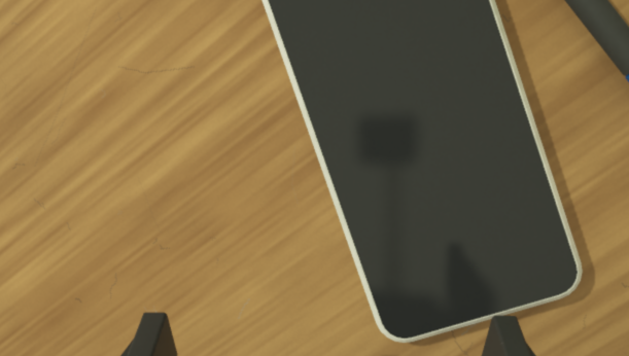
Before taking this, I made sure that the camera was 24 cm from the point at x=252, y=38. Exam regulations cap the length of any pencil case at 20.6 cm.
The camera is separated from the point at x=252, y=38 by 24 cm.
